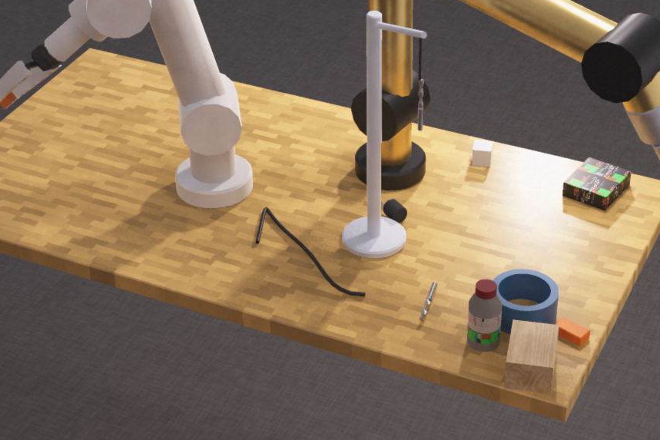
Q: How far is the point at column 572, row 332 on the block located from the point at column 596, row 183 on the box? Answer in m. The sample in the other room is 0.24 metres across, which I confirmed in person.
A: 0.37
